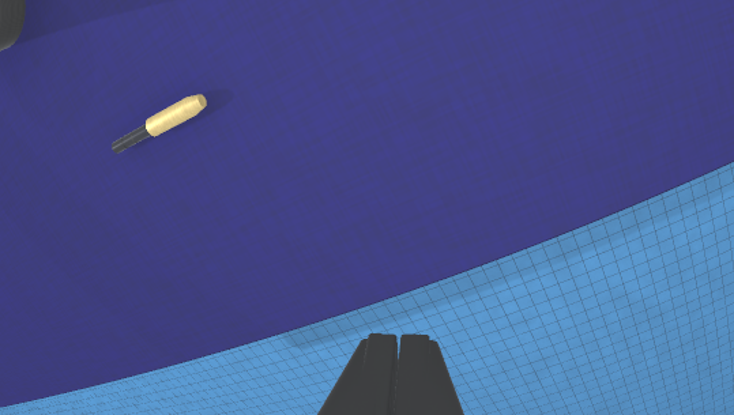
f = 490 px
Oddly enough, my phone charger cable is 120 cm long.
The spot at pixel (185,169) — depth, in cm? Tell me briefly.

24.1 cm, roughly.

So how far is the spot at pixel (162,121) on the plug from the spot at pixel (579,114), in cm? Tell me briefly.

~19.1 cm

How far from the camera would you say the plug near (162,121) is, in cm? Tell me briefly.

It's roughly 22.1 cm from the lens.

